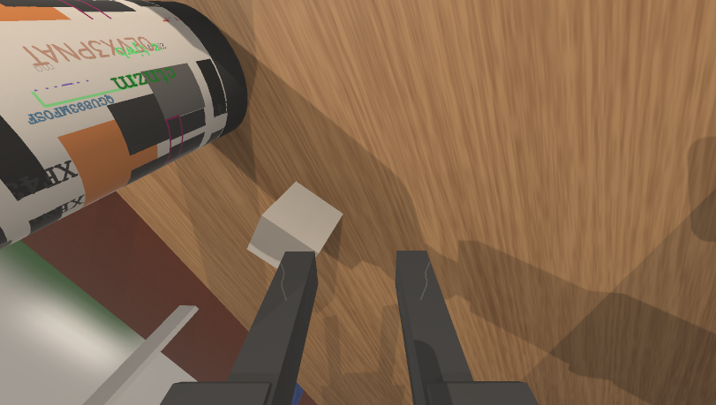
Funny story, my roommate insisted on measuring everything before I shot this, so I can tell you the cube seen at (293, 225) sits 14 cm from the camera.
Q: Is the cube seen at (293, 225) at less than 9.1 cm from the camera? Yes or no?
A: No.
